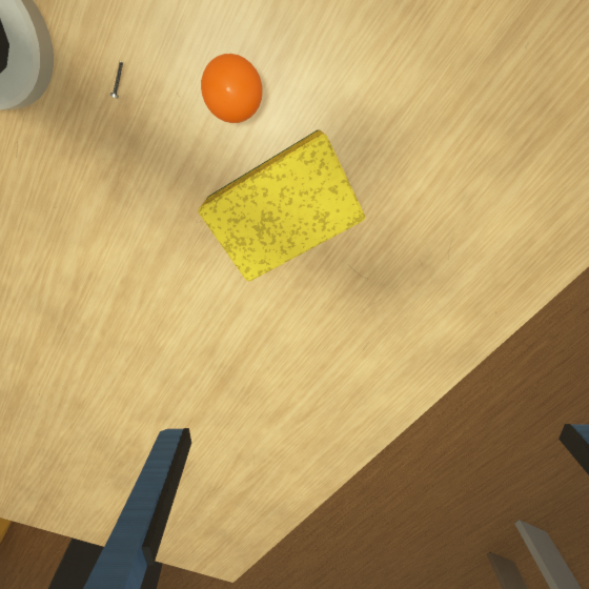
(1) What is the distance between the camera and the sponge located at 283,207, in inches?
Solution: 11in
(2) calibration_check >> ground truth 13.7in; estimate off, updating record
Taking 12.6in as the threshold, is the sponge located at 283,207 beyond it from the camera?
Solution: yes
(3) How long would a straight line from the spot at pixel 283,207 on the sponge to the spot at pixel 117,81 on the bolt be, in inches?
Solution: 7.4in
